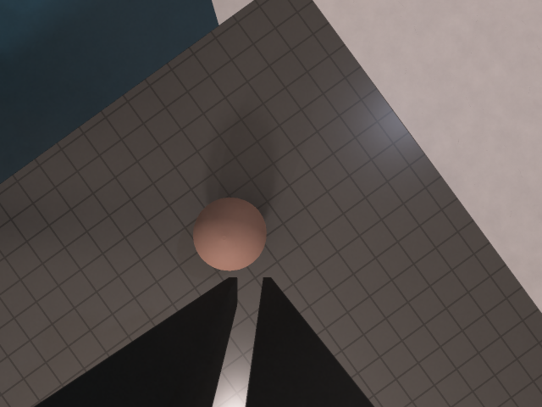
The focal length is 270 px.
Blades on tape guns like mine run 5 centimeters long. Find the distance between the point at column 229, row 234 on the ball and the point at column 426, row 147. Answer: about 112.4 centimeters
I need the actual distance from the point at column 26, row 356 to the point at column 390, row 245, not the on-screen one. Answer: about 42.3 centimeters
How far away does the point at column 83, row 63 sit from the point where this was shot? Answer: about 61.1 centimeters
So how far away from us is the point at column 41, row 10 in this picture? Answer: about 47 centimeters
